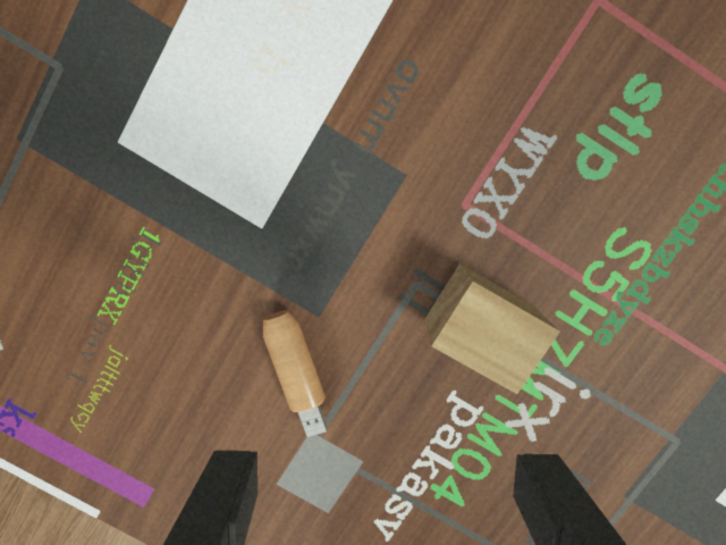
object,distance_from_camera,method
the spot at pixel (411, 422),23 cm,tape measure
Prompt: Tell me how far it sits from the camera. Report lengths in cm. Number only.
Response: 23

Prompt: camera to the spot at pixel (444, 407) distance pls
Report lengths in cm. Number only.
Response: 22.8

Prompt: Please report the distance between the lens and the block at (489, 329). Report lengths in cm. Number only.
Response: 18.9

